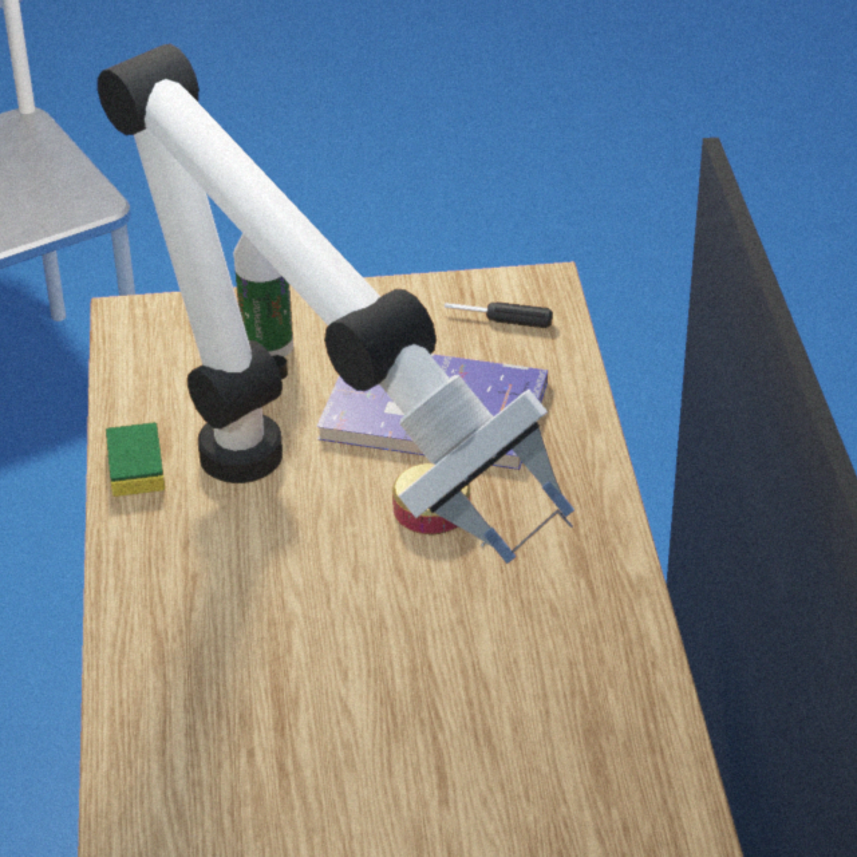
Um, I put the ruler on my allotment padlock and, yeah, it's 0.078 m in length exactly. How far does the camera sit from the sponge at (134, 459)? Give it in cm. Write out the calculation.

Real size ≈ 5.6 cm
Opposite edges: (109, 462), (160, 456)
Size in pixels = √((160 − 109)² + (462 − 456)²) = 51 px
Focal length ≈ 2120 px
Depth = focal length × real size ÷ size in pixels = 2120 × 5.6 ÷ 51 = 232.8 cm
